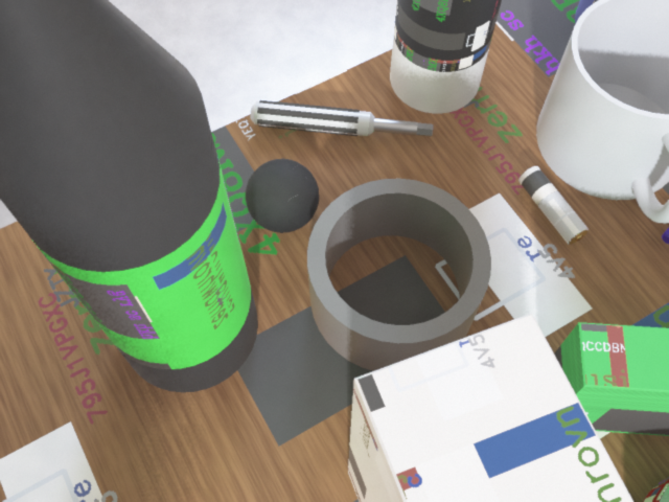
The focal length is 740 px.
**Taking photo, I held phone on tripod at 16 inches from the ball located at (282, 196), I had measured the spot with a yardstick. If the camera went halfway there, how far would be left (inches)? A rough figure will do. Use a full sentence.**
That comes to 8 inches.

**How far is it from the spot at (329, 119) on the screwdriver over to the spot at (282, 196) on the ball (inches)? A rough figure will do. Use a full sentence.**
Going straight from the spot at (329, 119) on the screwdriver to the spot at (282, 196) on the ball covers 3 inches.

